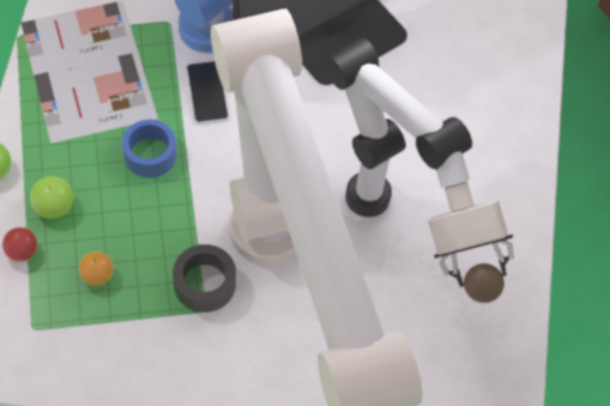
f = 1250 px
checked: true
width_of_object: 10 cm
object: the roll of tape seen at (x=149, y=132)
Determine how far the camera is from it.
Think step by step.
Actual size ≈ 10.0 cm (from the question)
Endpoints: (122, 149), (175, 149)
Size in pixels = 175 - 122 = 53 px
Distance = focal length × actual size / size in pixels = 1250 × 10.0 / 53 = 235.8 cm
